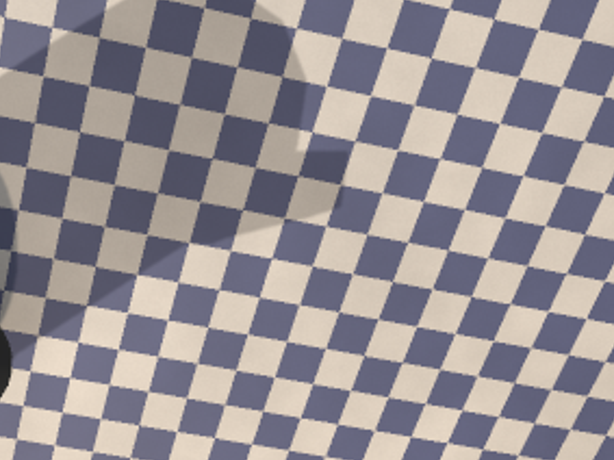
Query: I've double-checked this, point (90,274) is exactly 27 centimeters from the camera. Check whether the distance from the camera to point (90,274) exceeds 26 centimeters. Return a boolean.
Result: True
